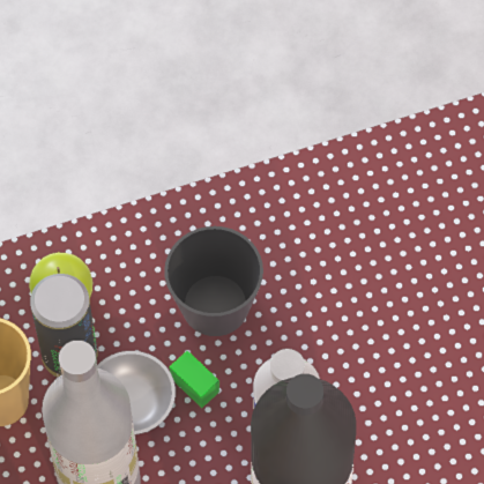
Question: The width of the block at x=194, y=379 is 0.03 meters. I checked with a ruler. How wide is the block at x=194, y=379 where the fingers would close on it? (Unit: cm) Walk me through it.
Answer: Actual size ≈ 3.0 cm, as given
So the width is 3.0 cm.
